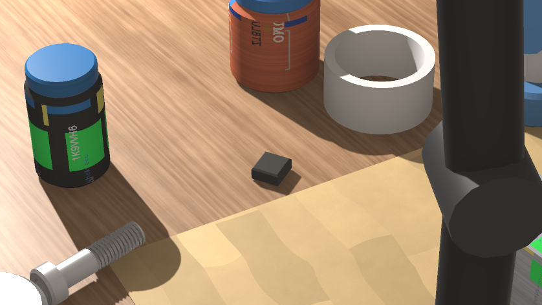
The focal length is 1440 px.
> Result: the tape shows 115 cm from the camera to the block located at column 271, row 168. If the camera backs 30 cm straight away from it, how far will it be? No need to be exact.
145 cm
